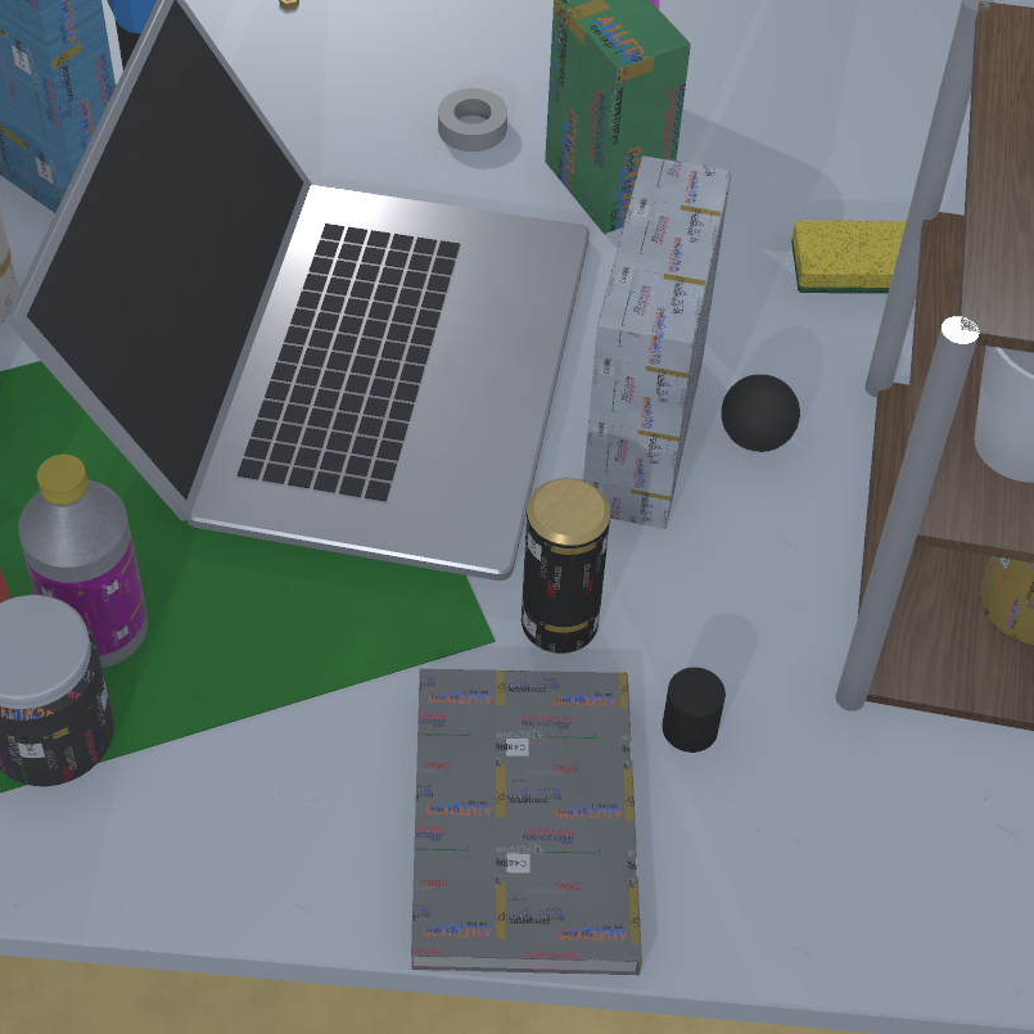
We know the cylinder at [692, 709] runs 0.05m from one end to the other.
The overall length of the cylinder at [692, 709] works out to 0.05m.
